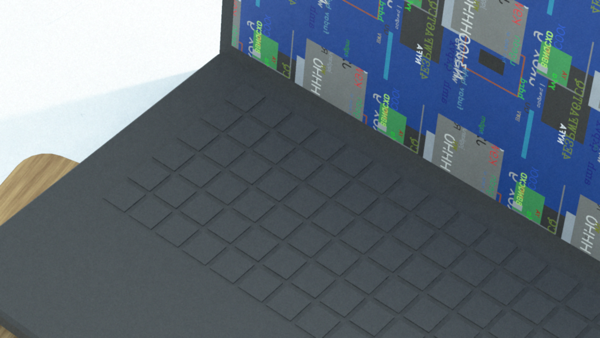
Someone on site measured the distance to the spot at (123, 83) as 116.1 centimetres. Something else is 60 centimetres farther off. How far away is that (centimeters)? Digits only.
176.1
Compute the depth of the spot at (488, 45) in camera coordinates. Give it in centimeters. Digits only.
101.5
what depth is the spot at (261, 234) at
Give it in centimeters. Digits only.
106.1
